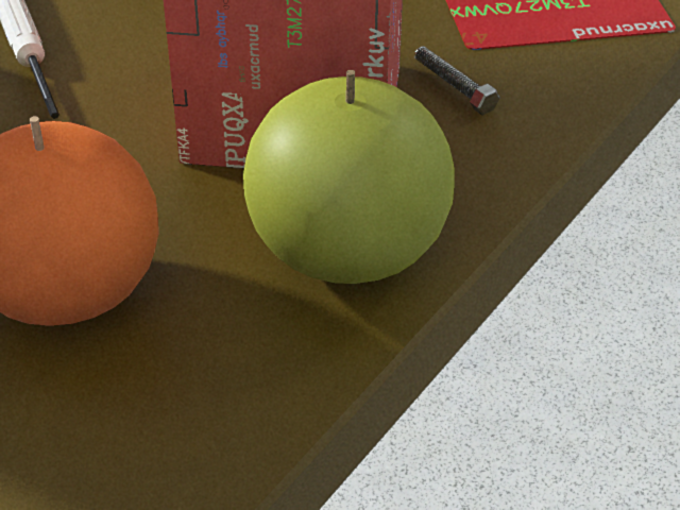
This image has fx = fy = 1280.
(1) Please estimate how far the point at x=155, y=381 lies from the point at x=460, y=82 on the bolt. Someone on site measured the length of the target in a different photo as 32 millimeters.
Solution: around 173 millimeters
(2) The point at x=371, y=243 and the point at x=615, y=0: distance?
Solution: around 213 millimeters
